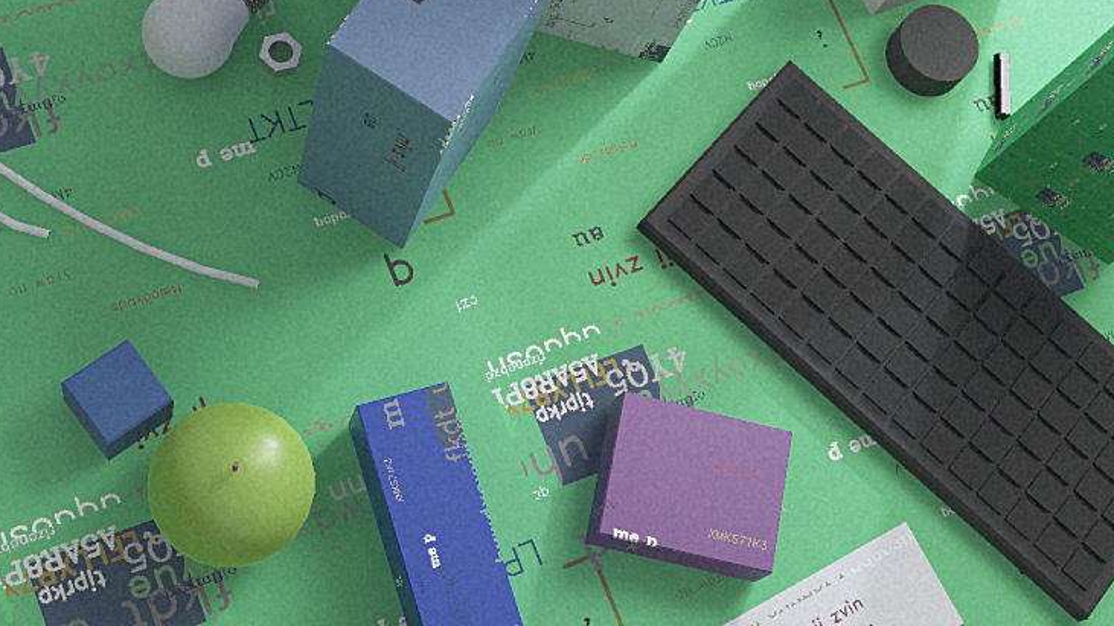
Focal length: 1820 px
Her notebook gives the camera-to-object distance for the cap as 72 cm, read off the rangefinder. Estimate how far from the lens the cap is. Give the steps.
Distance = 72.0 cm, as given
Answer: 72.0 cm
